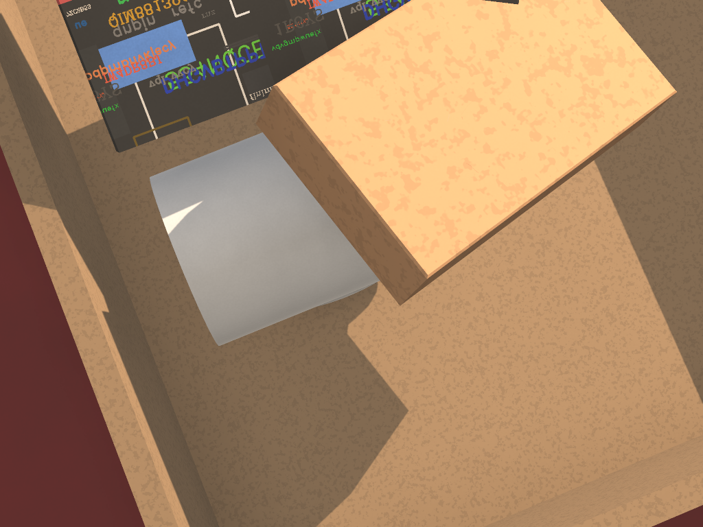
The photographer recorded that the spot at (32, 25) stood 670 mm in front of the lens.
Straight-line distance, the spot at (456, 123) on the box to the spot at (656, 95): 93 mm.
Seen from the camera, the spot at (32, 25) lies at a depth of 670 mm.
